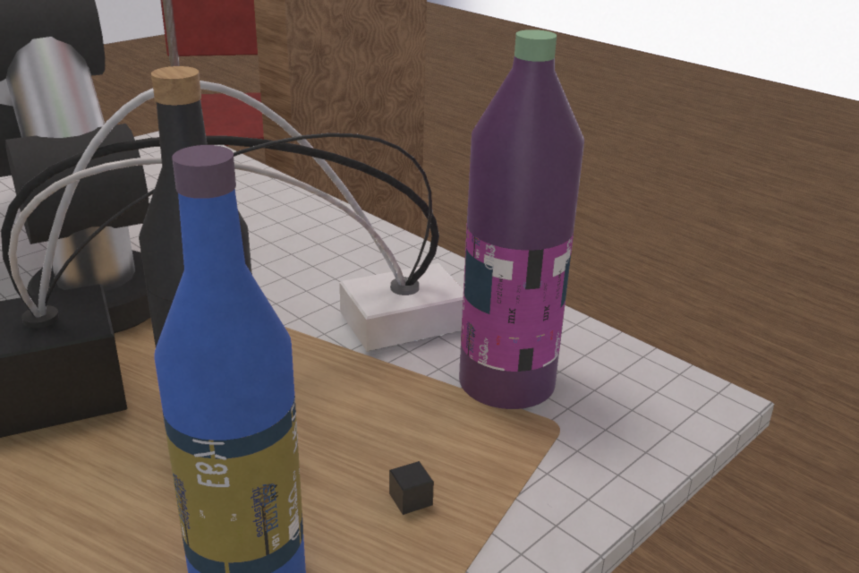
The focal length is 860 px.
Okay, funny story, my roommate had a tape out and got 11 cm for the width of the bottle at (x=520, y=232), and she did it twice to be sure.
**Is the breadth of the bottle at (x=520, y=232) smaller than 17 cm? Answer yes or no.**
Yes.

